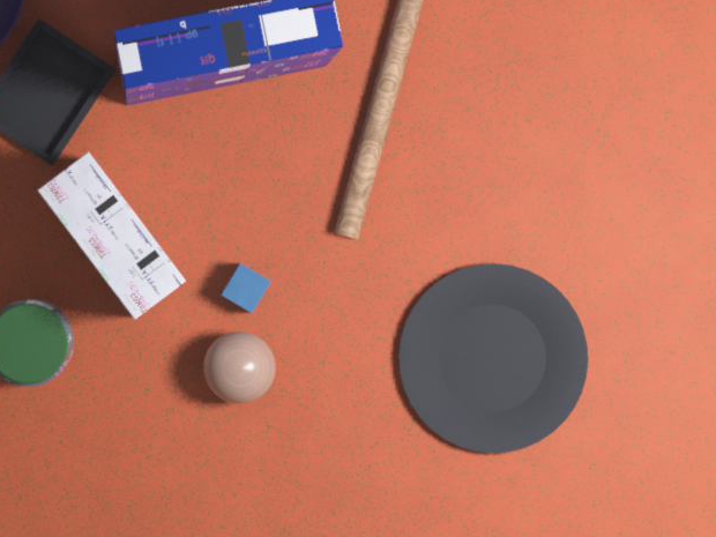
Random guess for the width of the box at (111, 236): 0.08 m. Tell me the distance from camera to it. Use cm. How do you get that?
Actual size: about 6.0 cm
Edges: (86, 255), (136, 216)
Apparent size = sqrt((136 - 86)^2 + (255 - 216)^2) = 63 px
Focal length: about 3360 px
Distance = focal length * actual size / apparent size = 3360 * 6.0 / 63 = 320.0 cm
